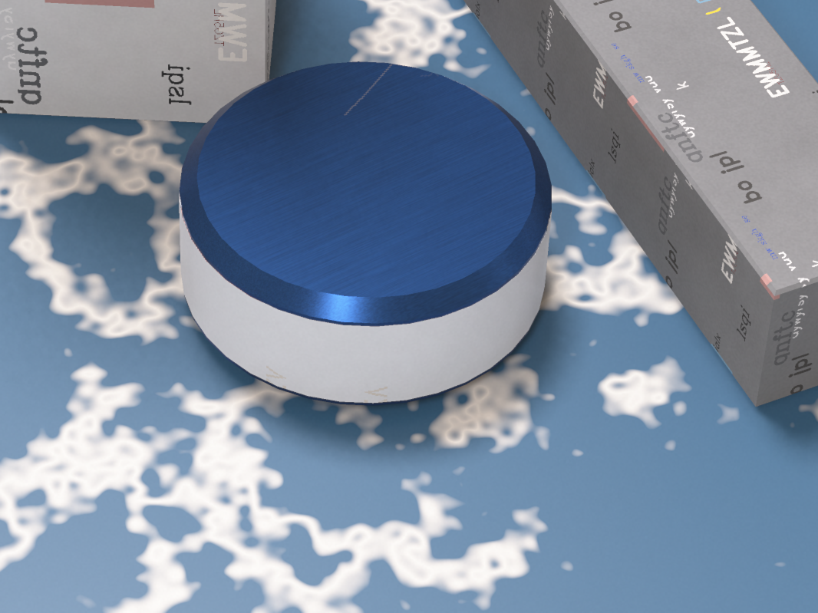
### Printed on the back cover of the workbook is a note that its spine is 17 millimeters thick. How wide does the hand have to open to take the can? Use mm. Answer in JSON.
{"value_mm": 83}

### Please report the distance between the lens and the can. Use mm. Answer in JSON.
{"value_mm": 714}

